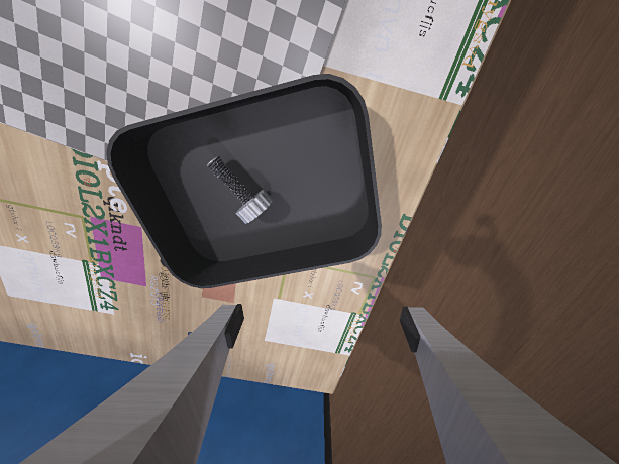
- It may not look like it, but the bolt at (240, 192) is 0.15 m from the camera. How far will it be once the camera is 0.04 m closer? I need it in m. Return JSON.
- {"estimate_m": 0.11}
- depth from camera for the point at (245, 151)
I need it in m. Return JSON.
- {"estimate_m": 0.155}
